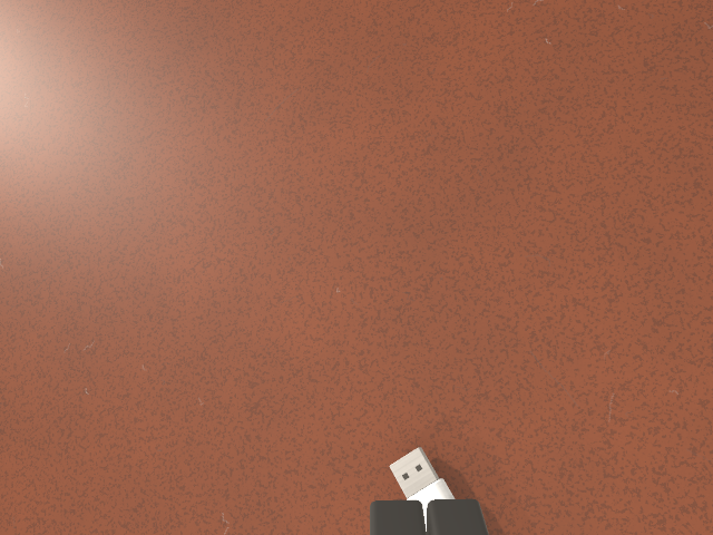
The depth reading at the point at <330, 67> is 25.3 cm.
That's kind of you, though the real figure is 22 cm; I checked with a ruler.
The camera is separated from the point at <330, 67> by 22 cm.
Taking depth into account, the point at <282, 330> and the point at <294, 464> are 4.4 cm apart.
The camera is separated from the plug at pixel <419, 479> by 16.7 cm.
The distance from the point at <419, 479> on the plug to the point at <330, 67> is 14.9 cm.
